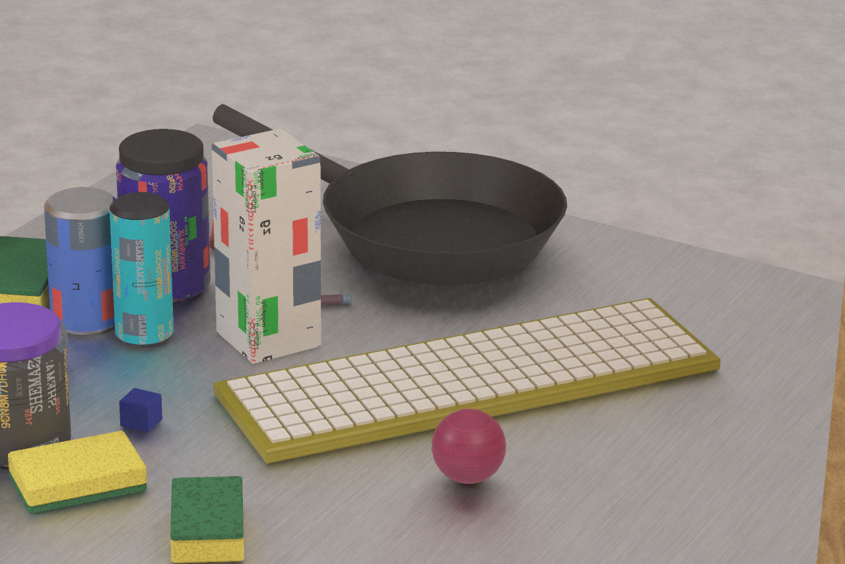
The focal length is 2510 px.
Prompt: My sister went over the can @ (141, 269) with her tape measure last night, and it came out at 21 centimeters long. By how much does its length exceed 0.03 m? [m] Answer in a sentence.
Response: That would be 0.18 m.

